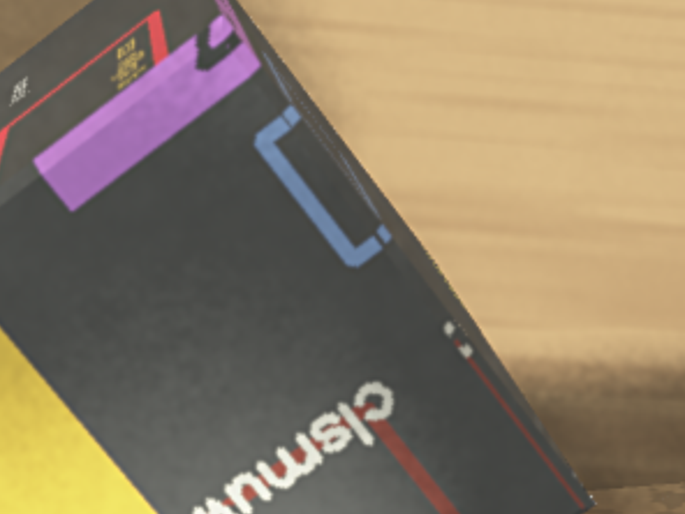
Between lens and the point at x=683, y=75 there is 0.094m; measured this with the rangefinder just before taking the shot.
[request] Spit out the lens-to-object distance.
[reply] 0.094m
